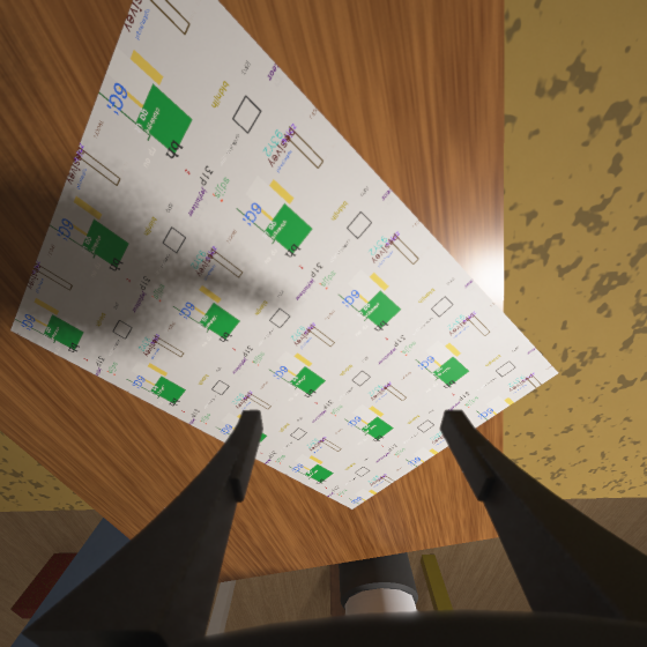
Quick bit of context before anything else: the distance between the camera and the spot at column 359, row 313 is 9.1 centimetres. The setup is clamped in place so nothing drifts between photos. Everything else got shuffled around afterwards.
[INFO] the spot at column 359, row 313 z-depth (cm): 9.1
